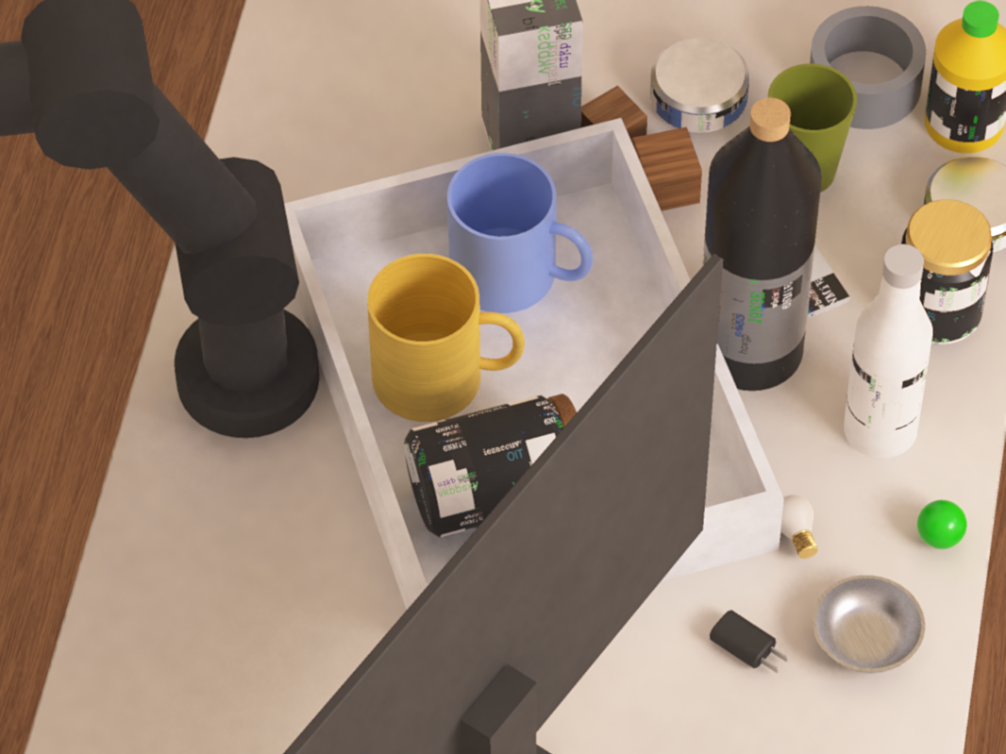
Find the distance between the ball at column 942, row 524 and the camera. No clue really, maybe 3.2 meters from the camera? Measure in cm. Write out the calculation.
Real span ≈ 3.9 cm
Edge pixels: (924, 506), (959, 541)
Apparent span = √((959 − 924)² + (541 − 506)²) = 49 px
Focal length ≈ 3710 px
Depth = focal length × real span ÷ apparent span = 3710 × 3.9 ÷ 49 = 295.3 cm
